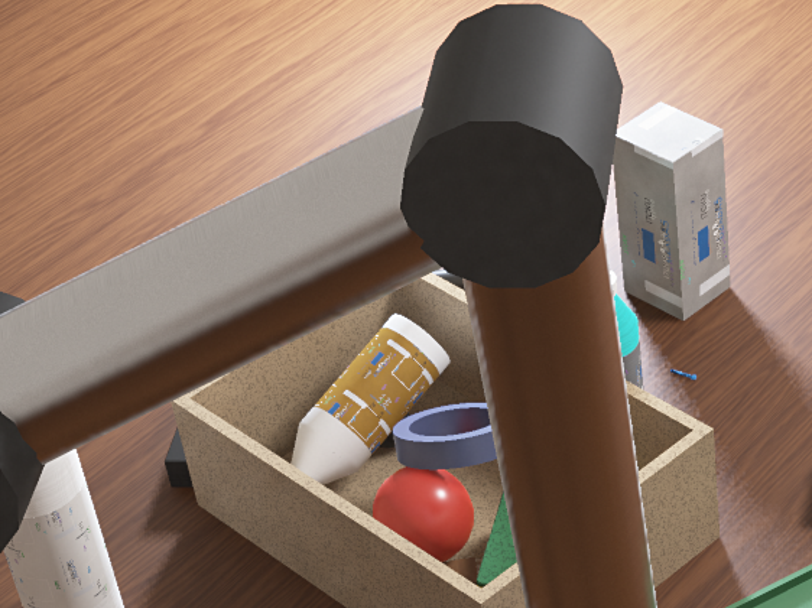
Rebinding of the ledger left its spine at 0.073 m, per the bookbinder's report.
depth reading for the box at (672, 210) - 2.1 m
